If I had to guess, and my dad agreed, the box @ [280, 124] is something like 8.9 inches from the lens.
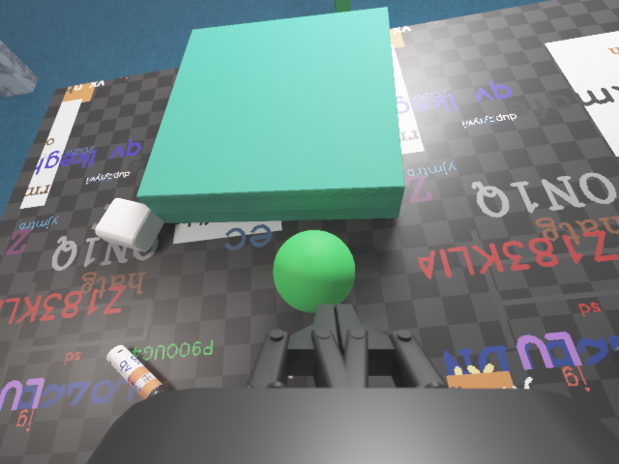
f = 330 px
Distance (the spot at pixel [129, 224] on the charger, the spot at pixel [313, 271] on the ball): 7.2 inches
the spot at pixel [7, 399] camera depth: 10.3 inches
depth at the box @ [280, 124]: 11.3 inches
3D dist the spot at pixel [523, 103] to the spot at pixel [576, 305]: 7.9 inches
